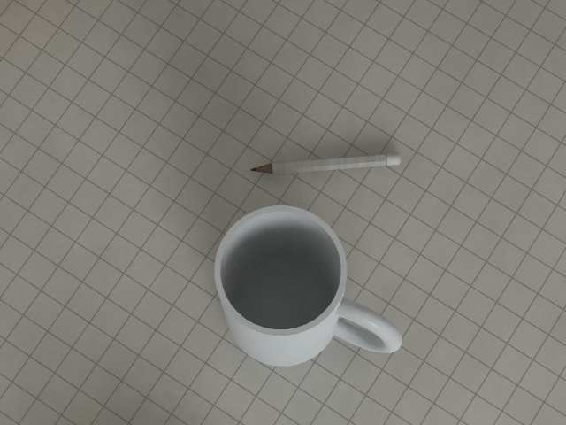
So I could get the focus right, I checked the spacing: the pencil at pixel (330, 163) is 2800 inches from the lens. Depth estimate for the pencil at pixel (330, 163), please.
About 30 inches, going by the photo. Is 2800 inches a typo?
